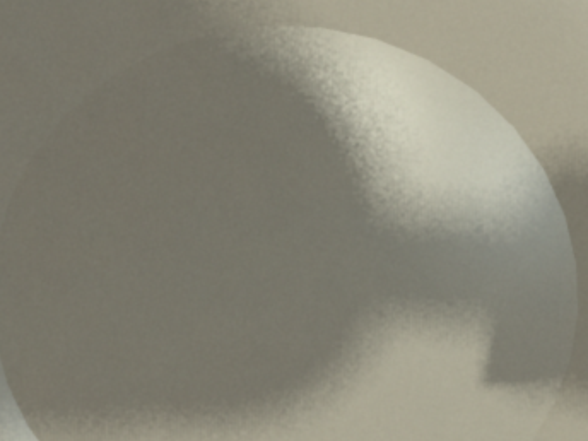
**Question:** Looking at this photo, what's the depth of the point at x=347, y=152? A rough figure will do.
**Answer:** About 16 centimeters.

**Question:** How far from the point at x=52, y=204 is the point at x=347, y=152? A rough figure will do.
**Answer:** About 6 centimeters.

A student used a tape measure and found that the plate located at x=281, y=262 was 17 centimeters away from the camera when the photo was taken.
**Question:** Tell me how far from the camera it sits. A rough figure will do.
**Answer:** 17 centimeters.

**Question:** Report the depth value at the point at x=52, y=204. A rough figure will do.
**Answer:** About 17 centimeters.

